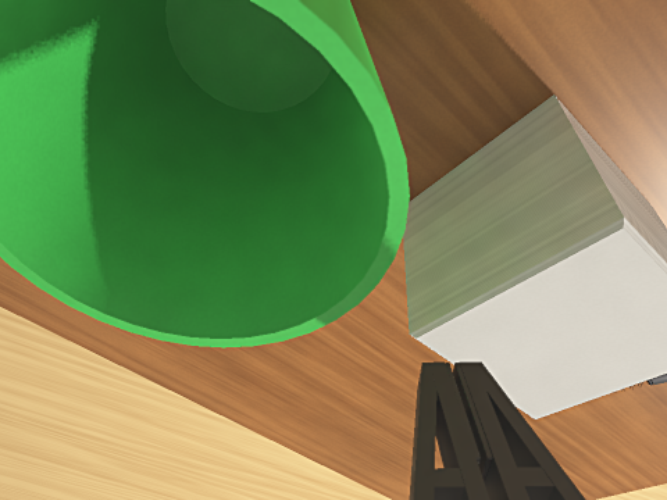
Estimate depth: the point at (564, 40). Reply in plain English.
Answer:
Estimated at 139mm.
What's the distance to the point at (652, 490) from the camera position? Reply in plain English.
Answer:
The camera is 322mm from the point at (652, 490).
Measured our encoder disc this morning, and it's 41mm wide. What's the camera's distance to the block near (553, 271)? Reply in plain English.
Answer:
It's about 117mm away.
